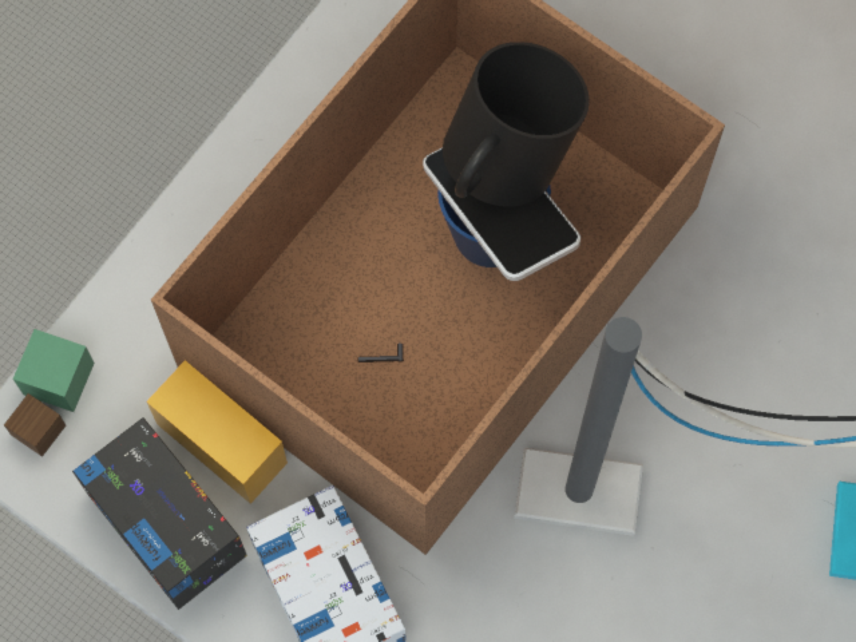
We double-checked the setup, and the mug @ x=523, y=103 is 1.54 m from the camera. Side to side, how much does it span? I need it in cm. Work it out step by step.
Depth ~ 154.0 cm (from the question)
Opposite edges: (460, 103), (567, 151)
Size in the image = sqrt((567 - 460)**2 + (151 - 103)**2) = 117 px
Focal length ~ 2030 px
Real size = depth * size in the image / focal length = 154.0 * 117 / 2030 = 8.9 cm
